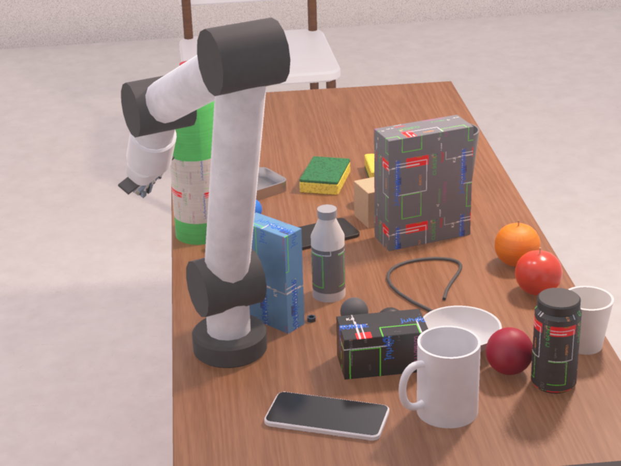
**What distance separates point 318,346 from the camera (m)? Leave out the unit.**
1.86

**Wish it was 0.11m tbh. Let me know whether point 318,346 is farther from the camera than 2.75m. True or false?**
false

